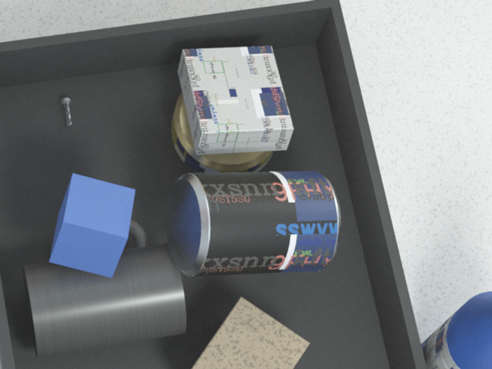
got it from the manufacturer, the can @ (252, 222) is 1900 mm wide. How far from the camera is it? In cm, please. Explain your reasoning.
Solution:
1900 mm can't be right, so I'll go by the picture.
Actual size: about 7.3 cm
Opposite edges: (252, 172), (254, 273)
Apparent size = sqrt((254 - 252)^2 + (273 - 172)^2) = 101 px
Focal length: about 1590 px
Depth = focal length * actual size / apparent size = 1590 * 7.3 / 101 = 114.9 cm
